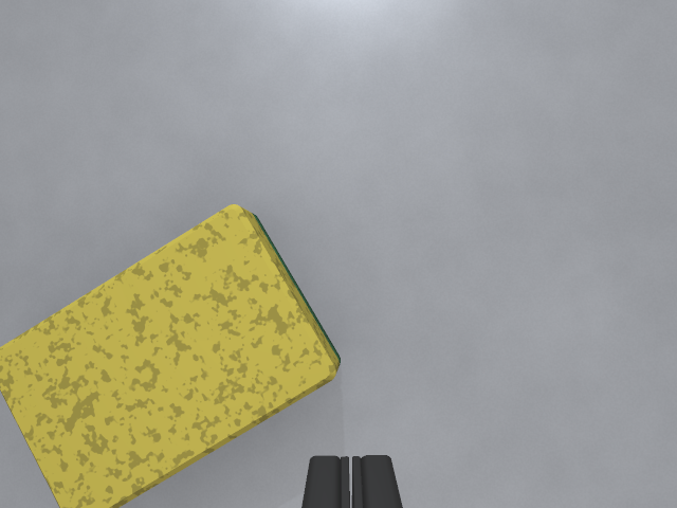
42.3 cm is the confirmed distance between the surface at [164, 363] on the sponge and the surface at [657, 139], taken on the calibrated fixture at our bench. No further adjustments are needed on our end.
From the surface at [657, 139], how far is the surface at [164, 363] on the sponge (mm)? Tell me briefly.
423 millimetres, as you mentioned.
